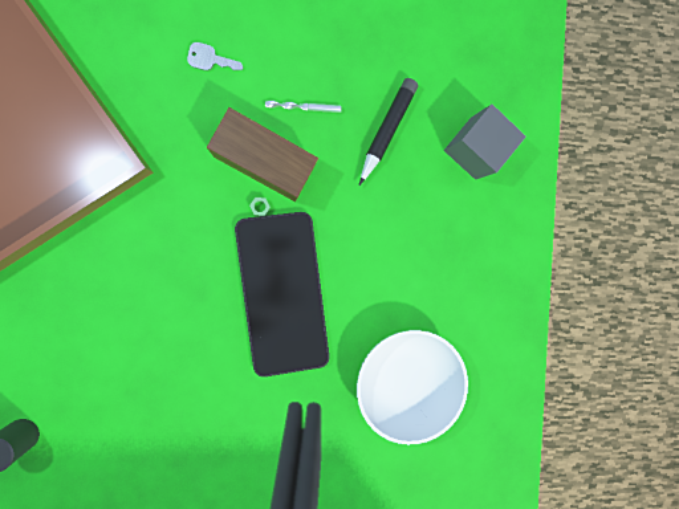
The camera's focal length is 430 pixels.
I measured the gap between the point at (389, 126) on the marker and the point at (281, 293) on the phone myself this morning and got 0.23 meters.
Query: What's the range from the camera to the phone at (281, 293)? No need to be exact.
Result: about 0.5 meters
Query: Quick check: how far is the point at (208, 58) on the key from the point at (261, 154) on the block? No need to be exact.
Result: about 0.14 meters
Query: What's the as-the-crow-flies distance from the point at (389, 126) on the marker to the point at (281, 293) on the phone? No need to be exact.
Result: 0.23 meters
